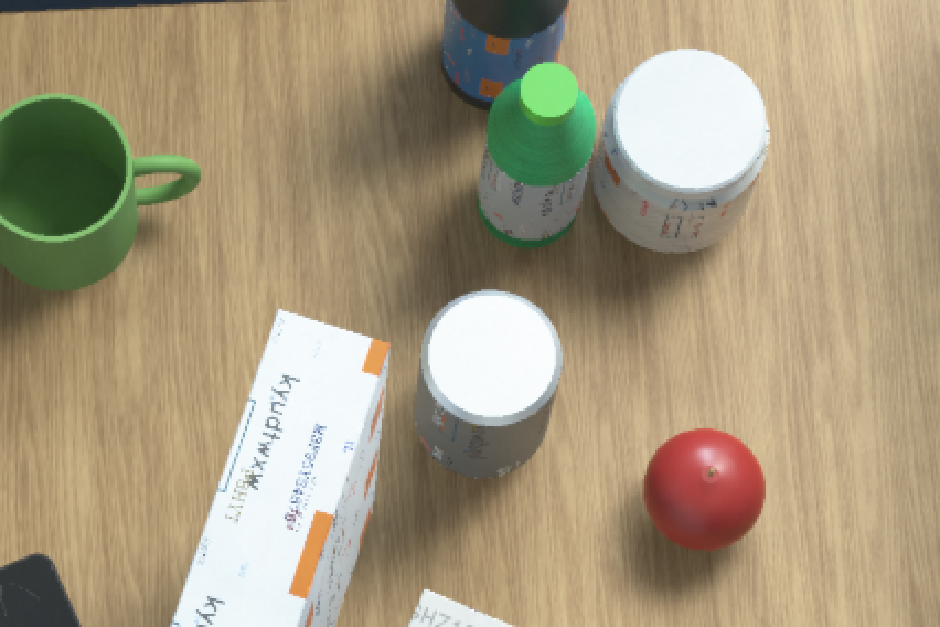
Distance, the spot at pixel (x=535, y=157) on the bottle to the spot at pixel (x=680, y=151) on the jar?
0.09 m
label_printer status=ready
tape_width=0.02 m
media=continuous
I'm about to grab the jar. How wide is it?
0.09 m
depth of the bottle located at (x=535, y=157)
2.03 m
